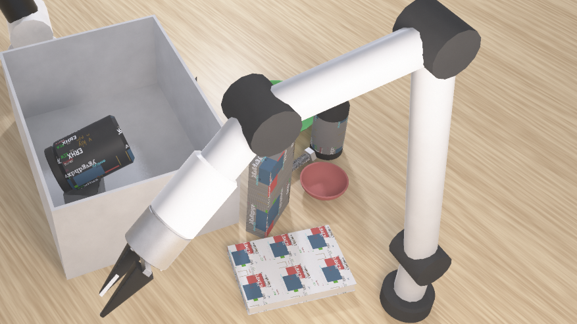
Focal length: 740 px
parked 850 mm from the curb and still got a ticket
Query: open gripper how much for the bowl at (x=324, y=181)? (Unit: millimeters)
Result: 84 mm
